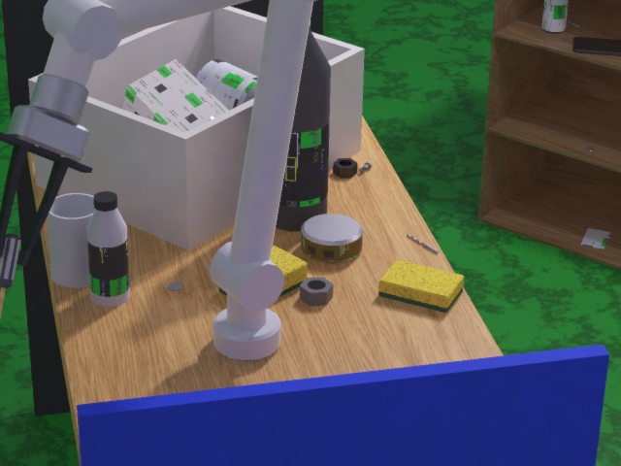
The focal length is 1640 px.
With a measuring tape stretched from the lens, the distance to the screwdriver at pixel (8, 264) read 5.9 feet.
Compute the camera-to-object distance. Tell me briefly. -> The depth is 5.9 feet.
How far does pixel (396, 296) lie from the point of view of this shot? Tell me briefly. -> Depth: 7.1 feet.
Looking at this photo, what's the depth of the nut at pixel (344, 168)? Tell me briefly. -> The camera is 8.1 feet from the nut at pixel (344, 168).
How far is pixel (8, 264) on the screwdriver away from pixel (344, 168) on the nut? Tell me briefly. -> It comes to 2.6 feet.
